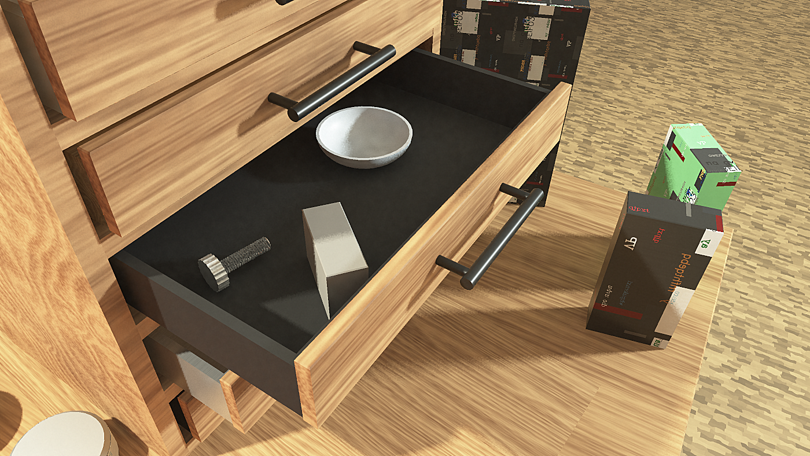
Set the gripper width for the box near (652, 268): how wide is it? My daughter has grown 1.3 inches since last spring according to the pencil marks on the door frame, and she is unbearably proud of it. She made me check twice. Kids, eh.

roughly 3.7 inches

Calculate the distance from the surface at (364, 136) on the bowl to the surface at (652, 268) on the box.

roughly 12.6 inches

